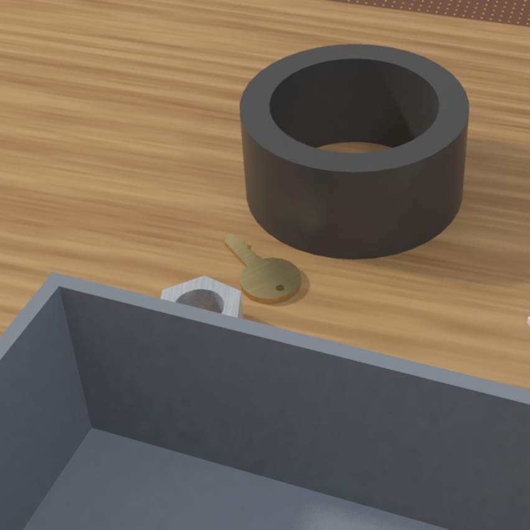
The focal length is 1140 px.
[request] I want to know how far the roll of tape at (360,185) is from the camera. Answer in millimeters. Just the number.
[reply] 477
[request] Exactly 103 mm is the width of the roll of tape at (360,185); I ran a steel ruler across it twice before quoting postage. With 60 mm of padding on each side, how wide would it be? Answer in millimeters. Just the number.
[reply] 223
